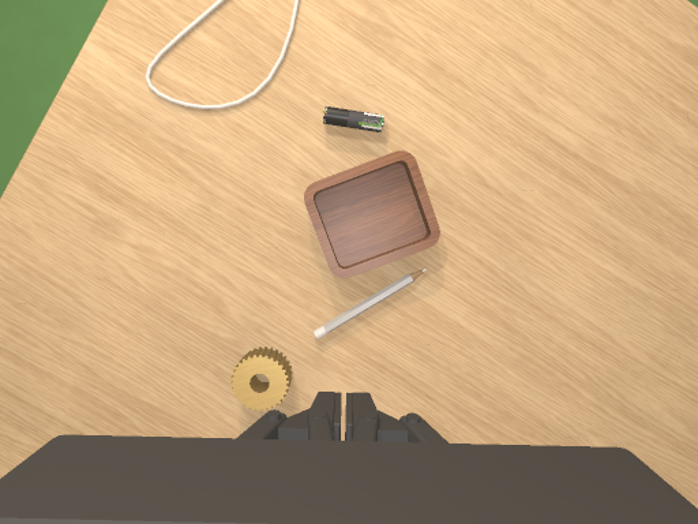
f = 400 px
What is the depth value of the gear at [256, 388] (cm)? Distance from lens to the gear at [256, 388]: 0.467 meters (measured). 46.7 cm.
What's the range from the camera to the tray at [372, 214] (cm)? 46.3 cm.
